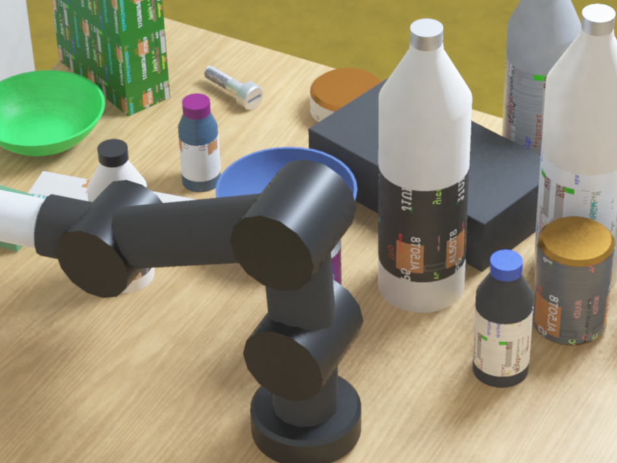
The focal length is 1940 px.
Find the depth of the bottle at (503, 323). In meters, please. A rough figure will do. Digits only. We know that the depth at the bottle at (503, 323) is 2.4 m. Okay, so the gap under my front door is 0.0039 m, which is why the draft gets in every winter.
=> 2.4
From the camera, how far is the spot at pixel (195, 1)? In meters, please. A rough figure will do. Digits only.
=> 5.3
